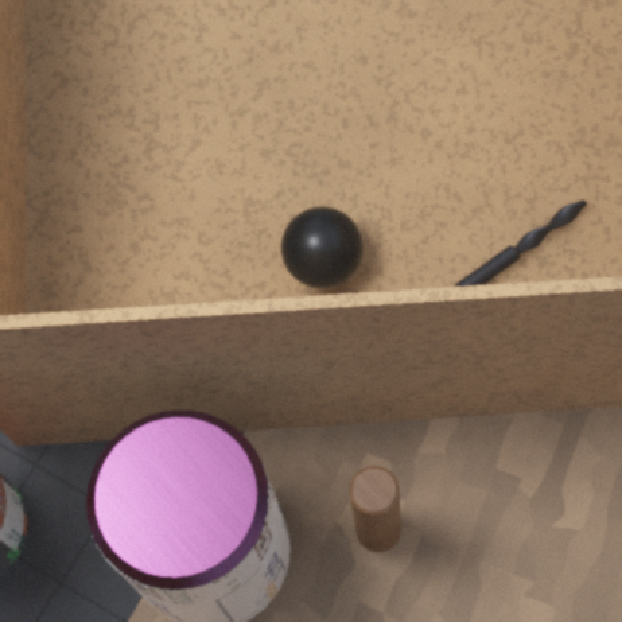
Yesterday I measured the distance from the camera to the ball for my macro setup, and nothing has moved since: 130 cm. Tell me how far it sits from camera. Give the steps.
Depth = 130.0 cm (as stated)
There's nothing to calculate: the depth is 130.0 cm.
